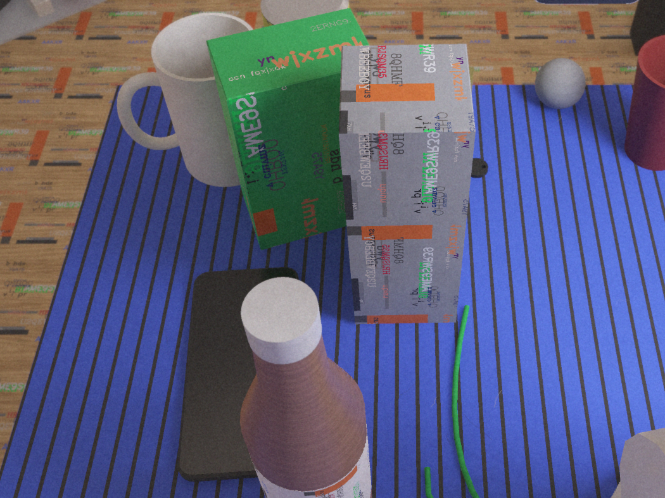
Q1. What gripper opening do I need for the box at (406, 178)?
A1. 0.071 metres

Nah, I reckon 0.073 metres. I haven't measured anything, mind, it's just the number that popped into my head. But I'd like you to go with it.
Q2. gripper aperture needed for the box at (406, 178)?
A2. 0.071 metres

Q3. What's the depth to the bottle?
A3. 0.348 metres

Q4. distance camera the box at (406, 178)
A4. 0.457 metres

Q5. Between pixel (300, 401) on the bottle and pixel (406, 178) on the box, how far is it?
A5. 0.158 metres

